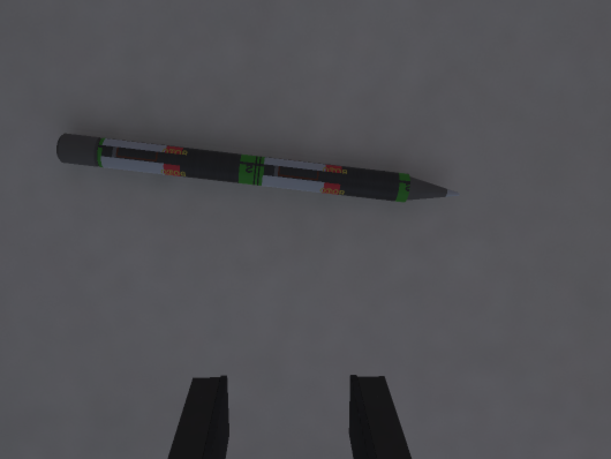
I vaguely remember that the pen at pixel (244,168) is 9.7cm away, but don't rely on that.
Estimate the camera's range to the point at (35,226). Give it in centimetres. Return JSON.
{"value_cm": 19.7}
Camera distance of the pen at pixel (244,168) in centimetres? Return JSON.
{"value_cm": 18.4}
